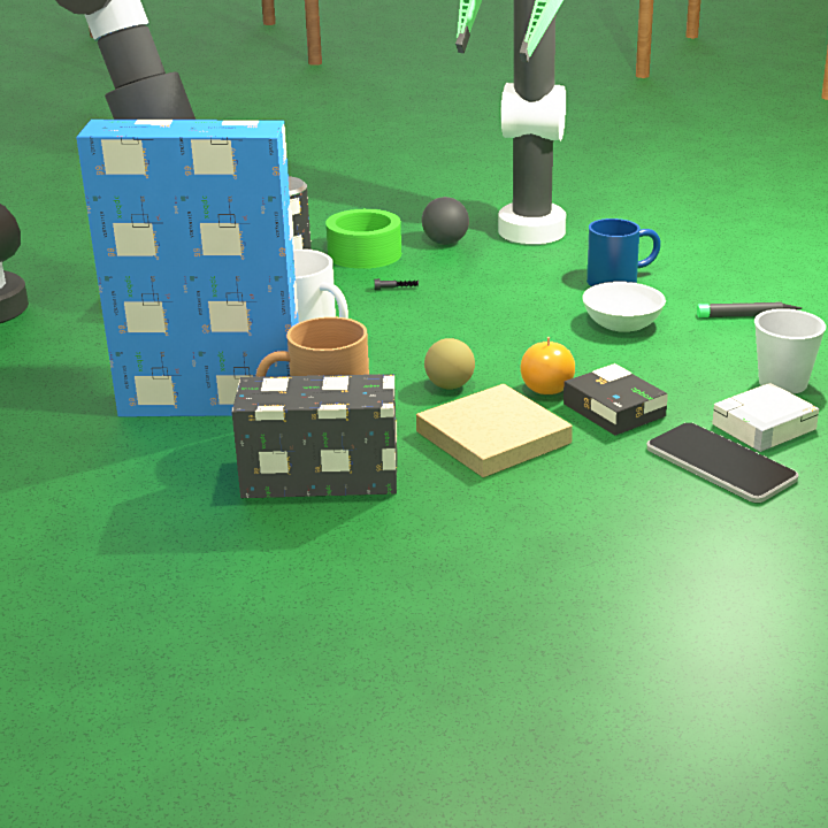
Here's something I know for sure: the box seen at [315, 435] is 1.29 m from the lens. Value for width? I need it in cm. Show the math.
Depth ≈ 129.0 cm, as given
Opposite edges: (235, 437), (396, 433)
Apparent size = √((396 - 235)² + (437 - 433)²) = 161 px
Focal length ≈ 1350 px
Physical size = depth · apparent size / focal length = 129.0 · 161 / 1350 = 15.4 cm
